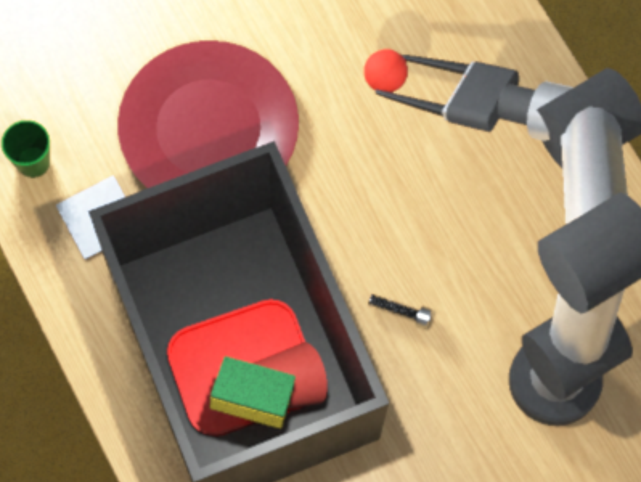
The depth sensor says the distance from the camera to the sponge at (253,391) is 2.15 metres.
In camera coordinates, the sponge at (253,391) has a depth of 2.15 metres.
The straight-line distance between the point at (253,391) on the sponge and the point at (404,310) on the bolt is 0.3 metres.
